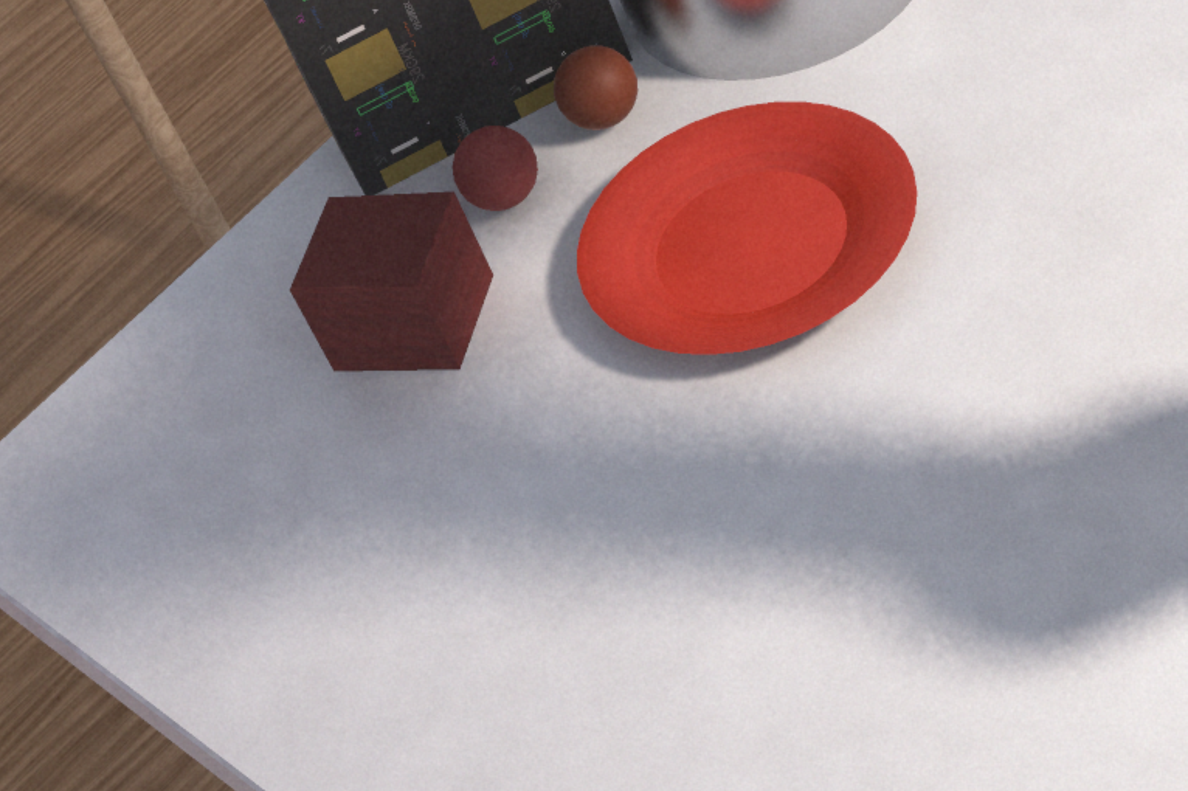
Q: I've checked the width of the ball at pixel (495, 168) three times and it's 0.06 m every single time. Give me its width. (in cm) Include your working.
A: Real span: about 6.0 cm (your figure)
There's nothing to calculate: the width is 6.0 cm.
